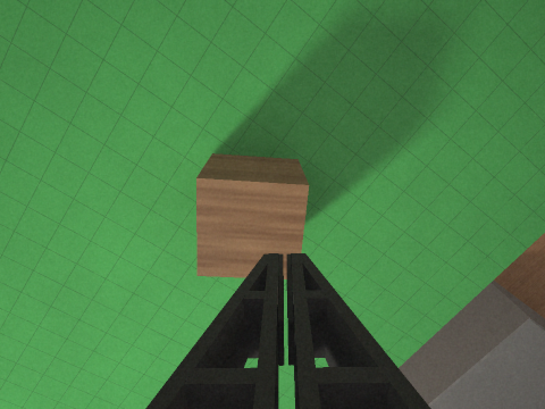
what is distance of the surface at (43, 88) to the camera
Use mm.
178 mm

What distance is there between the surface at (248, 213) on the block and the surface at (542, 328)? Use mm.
1001 mm

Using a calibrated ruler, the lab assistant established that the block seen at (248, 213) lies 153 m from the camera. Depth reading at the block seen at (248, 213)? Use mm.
153 m can't be right. It looks like about 153 mm.

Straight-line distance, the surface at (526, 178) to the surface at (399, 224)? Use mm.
82 mm

